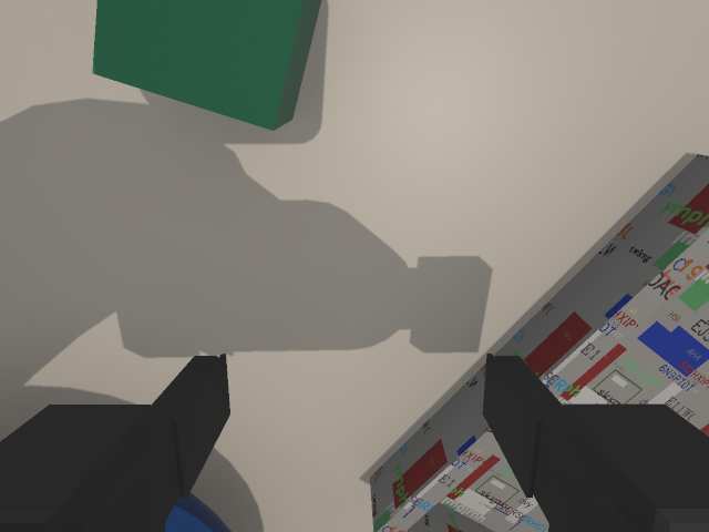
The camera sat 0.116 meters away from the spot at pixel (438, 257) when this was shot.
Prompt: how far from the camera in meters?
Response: 0.116 meters

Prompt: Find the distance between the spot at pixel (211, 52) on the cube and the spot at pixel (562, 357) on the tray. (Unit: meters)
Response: 0.103 meters

